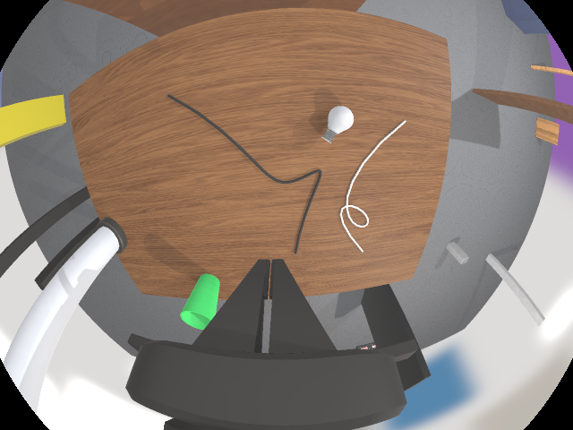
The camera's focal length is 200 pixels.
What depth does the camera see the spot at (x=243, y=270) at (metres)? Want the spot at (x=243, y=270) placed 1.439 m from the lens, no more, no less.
Maybe 0.385 m.

